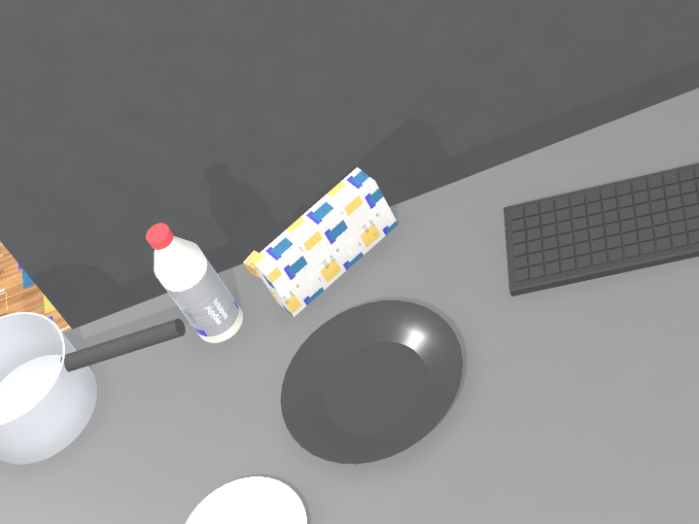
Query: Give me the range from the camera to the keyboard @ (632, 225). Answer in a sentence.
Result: Its depth is about 7.1 ft.
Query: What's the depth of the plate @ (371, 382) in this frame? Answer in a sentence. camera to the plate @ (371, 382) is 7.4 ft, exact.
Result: The depth is 7.4 ft.
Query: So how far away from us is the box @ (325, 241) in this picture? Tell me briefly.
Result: 7.6 ft from the camera.
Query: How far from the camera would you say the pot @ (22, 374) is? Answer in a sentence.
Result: That's 8.1 ft.
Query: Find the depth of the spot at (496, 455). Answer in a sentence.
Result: That's 7 ft.
